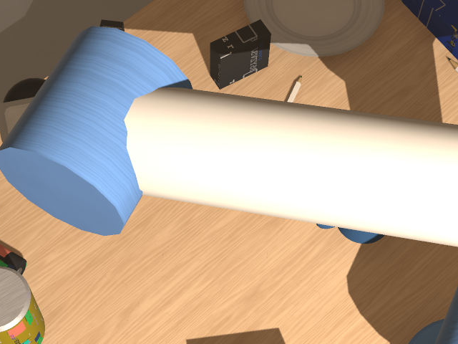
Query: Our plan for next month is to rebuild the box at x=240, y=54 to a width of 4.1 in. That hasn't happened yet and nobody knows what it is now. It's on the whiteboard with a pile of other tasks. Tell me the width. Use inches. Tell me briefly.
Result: The width of the box at x=240, y=54 is 3.4 in.
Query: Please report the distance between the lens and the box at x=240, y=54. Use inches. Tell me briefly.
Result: The camera sees the box at x=240, y=54 at a depth of 47.6 in.
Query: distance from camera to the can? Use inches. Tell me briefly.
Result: The distance from the camera to the can is 39.4 in.
